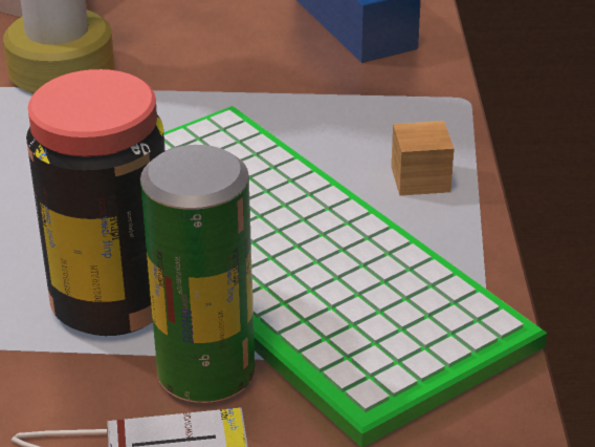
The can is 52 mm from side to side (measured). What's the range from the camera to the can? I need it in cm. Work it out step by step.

True size = 5.2 cm (given)
Opposite edges: (148, 275), (251, 271)
Apparent size = sqrt((251 - 148)^2 + (275 - 271)^2) = 103 px
Focal length: about 1400 px
Distance = focal length * true size / apparent size = 1400 * 5.2 / 103 = 70.7 cm
